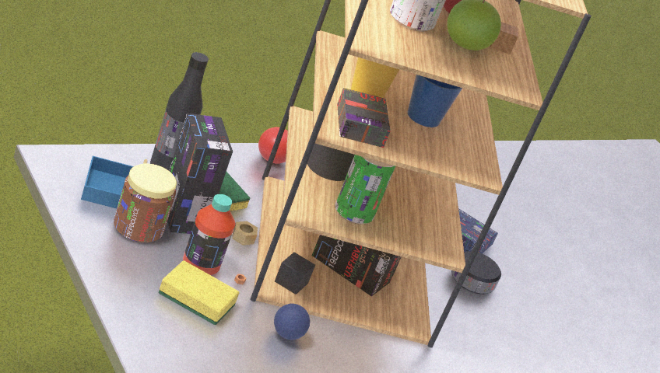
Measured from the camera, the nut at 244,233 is 2.26 metres away.
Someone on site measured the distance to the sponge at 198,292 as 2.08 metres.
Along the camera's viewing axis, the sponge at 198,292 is 2.08 metres out.
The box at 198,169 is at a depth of 2.17 metres.
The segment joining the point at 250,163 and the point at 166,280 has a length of 0.46 metres.
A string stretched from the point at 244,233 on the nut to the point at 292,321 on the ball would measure 0.25 metres.
